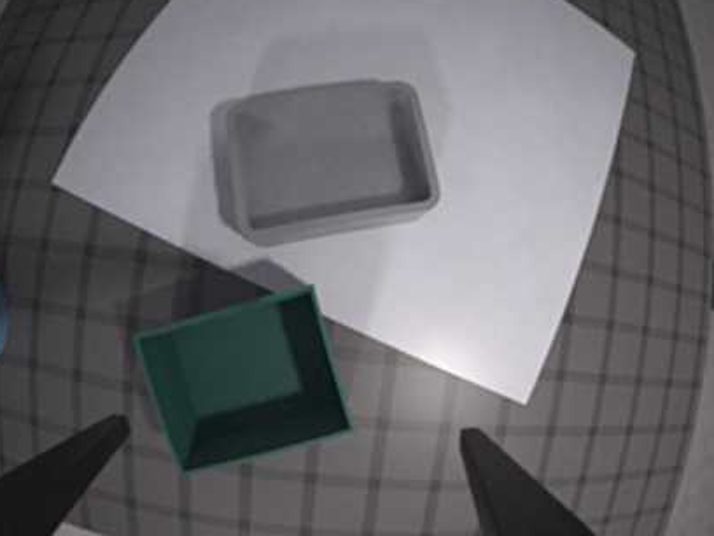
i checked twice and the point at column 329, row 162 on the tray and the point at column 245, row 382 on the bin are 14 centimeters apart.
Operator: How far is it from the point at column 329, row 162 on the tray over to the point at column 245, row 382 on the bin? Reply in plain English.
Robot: It comes to 14 centimeters.
